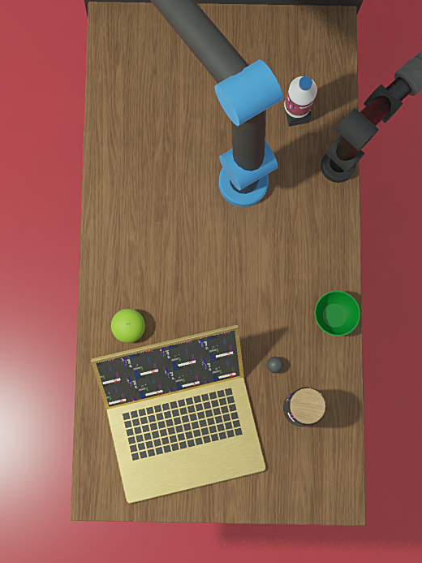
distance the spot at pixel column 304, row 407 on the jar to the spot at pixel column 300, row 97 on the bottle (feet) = 2
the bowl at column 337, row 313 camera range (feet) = 9
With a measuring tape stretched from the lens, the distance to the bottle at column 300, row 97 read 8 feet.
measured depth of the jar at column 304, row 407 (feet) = 8
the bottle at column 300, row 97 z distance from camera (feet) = 8
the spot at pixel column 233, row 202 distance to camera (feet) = 8
